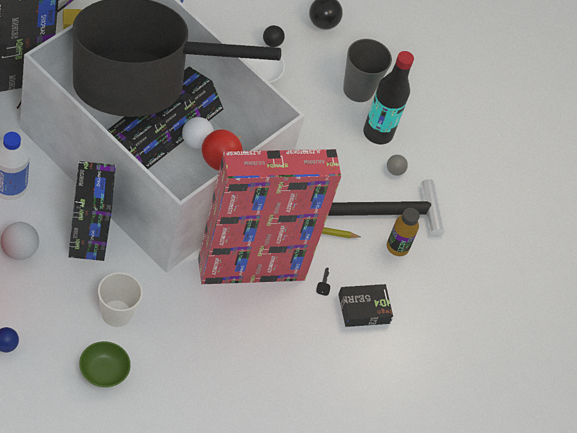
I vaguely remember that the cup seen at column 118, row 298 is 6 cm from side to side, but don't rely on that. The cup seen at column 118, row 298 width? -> 8 cm.
